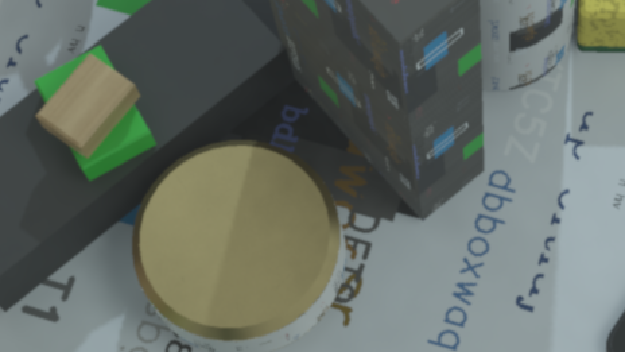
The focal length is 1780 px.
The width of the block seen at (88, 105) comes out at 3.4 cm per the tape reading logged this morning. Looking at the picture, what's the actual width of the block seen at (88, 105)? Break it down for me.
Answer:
Actual size ≈ 3.4 cm (from the question)
So the width is 3.4 cm.
